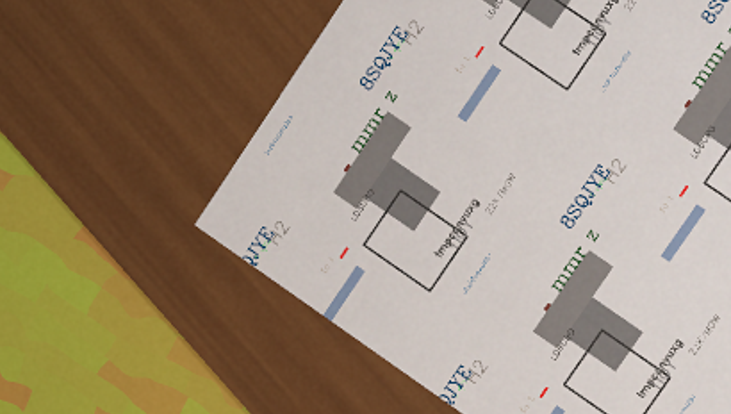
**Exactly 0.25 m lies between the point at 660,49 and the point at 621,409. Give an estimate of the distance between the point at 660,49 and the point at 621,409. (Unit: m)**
The 3D distance between the point at 660,49 and the point at 621,409 comes to 0.25 m.

